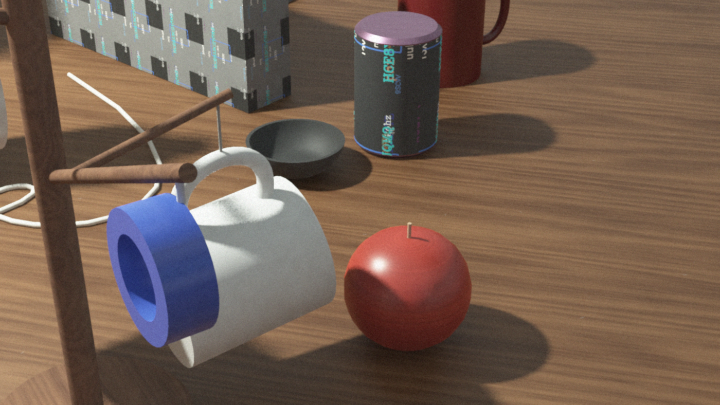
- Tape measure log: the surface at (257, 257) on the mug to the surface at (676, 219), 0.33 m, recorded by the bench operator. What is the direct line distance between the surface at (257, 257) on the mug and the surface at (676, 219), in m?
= 0.33
